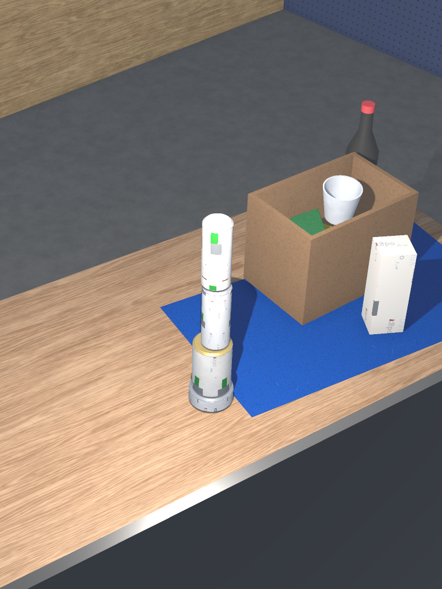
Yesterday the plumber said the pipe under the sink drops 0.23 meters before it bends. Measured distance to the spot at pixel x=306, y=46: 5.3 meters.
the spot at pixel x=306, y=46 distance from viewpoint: 5.3 meters
